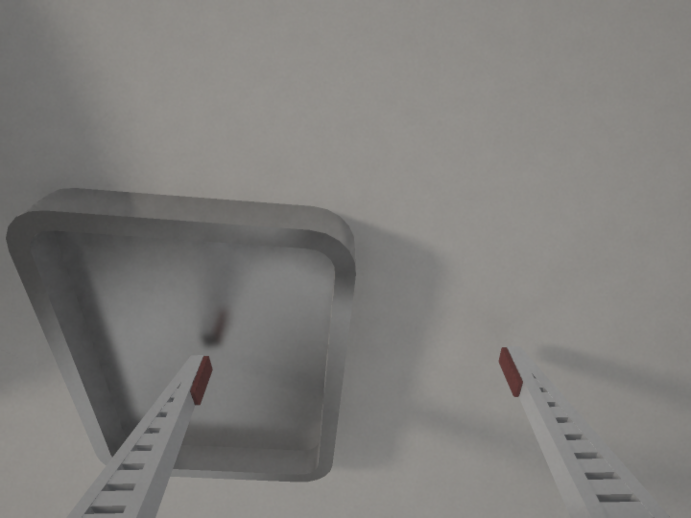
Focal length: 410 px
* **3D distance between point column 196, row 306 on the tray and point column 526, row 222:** 3.9 inches
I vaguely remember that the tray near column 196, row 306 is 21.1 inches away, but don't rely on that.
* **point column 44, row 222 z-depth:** 3.9 inches
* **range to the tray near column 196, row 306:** 5 inches
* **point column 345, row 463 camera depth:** 7.1 inches
